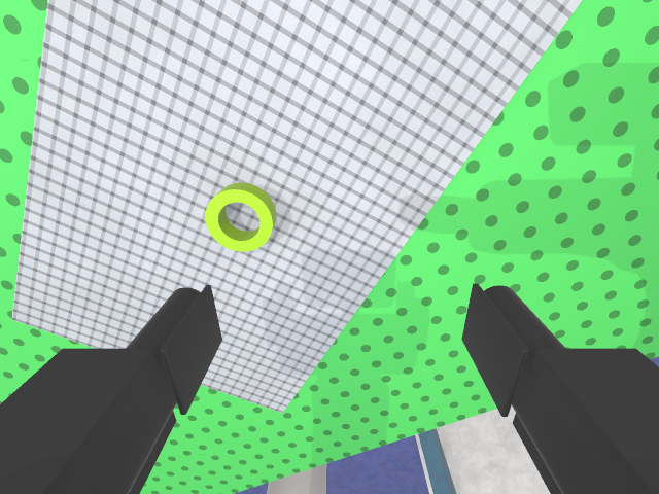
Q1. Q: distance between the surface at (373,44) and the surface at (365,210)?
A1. 11.5 cm

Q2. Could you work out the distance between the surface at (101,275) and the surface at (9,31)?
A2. 18.5 cm

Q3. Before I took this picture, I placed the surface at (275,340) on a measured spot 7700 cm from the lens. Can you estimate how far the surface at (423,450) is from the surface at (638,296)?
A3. 143.5 cm

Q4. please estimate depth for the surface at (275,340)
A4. That 7700 cm doesn't fit this picture. I'd estimate 32 cm.

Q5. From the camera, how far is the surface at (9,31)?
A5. 20.4 cm

